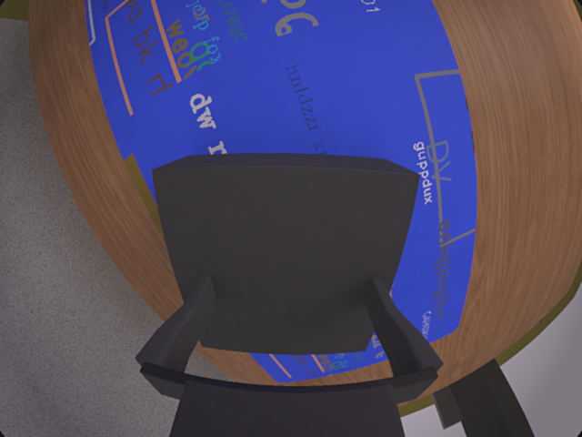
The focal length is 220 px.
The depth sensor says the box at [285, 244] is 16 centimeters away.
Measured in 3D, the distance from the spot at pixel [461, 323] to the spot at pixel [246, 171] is 47 centimeters.
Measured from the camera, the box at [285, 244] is 16 centimeters away.
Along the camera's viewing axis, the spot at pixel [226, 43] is 16 centimeters out.
